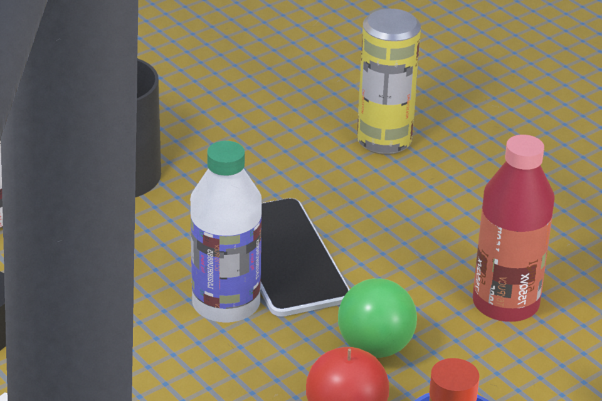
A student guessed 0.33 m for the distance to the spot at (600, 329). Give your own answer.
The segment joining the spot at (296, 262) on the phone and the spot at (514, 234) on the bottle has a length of 0.205 m.
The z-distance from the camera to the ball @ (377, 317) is 1.408 m.
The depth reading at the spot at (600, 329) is 1.484 m.
